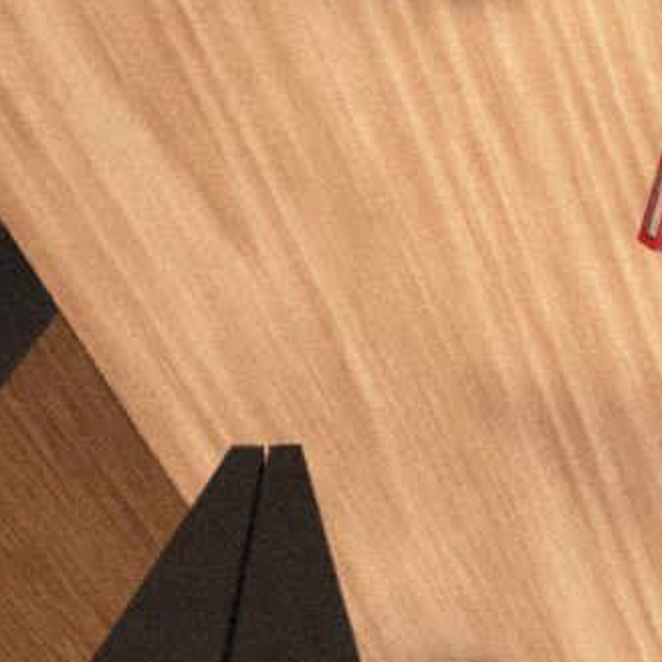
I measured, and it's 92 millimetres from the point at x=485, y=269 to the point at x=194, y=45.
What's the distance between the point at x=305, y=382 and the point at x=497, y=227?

67 millimetres

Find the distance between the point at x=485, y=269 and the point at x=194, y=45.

92 millimetres

